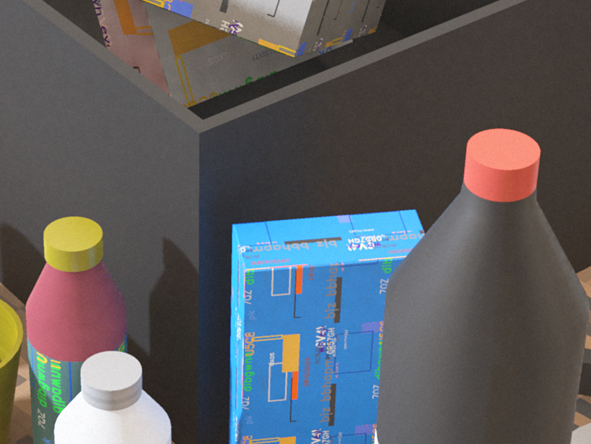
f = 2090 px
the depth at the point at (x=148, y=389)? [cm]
117
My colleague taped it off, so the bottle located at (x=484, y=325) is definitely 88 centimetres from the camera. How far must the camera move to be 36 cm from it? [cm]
52
